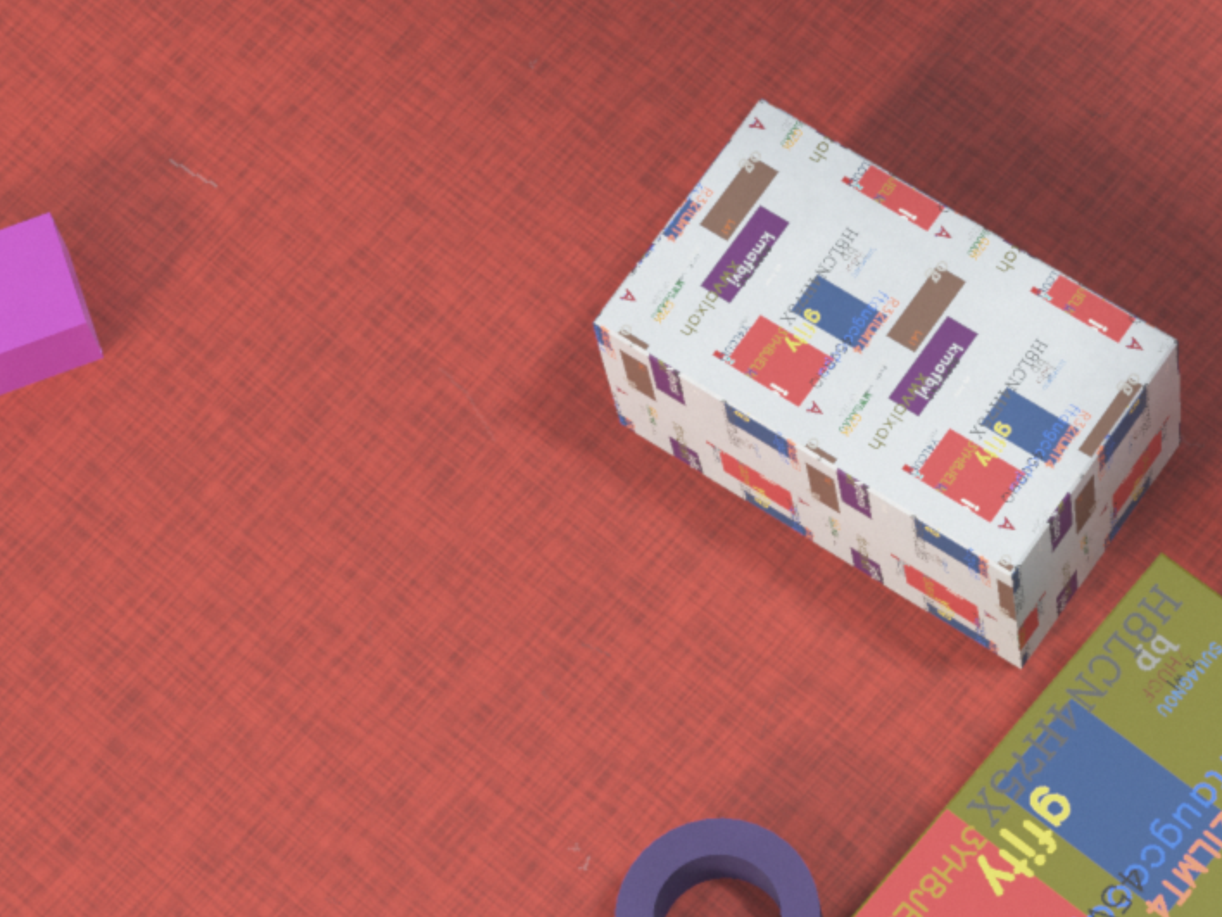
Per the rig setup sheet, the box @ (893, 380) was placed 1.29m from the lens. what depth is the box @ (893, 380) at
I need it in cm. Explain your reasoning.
Depth ≈ 129.0 cm (from the question)
No estimate is needed, so the answer is 129.0 cm.
